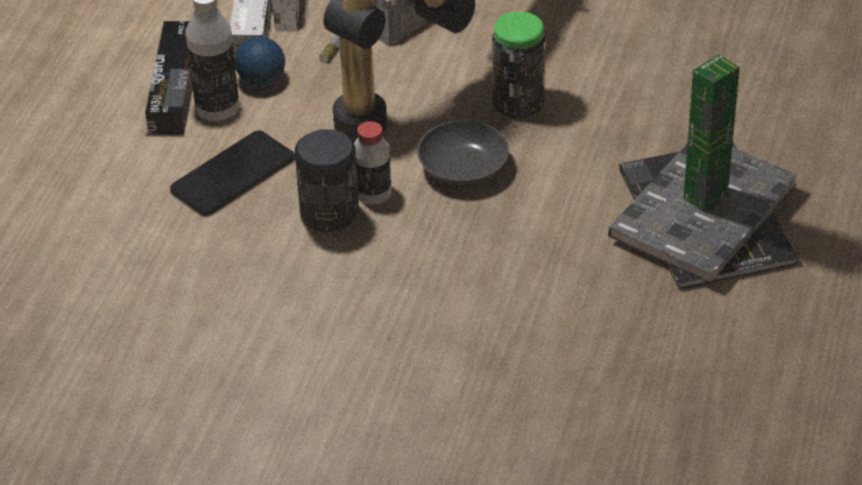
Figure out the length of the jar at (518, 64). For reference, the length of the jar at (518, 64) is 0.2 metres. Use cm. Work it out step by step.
Actual size ≈ 20.0 cm (from the question)
Answer: 20.0 cm
